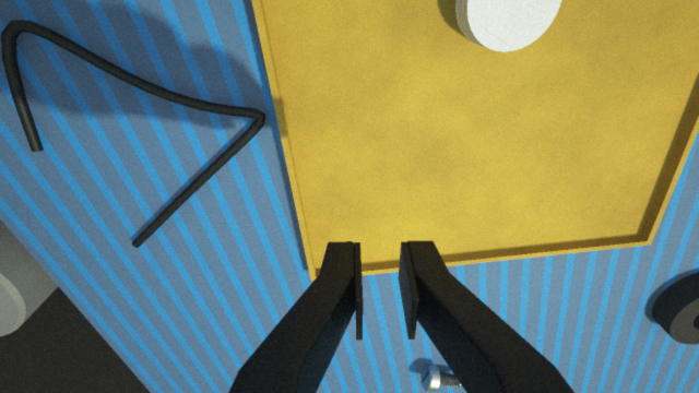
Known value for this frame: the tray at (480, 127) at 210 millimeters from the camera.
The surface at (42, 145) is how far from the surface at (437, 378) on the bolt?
~341 millimeters
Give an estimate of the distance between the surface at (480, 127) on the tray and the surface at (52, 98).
~246 millimeters
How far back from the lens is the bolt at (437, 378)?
~310 millimeters
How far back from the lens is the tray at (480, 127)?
210 millimeters
